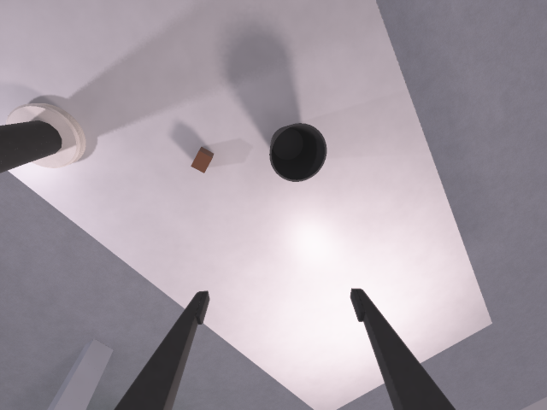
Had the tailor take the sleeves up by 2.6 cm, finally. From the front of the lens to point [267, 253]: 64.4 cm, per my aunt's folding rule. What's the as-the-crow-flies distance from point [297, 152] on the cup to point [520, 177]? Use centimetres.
236.5 cm
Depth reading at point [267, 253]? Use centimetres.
64.4 cm
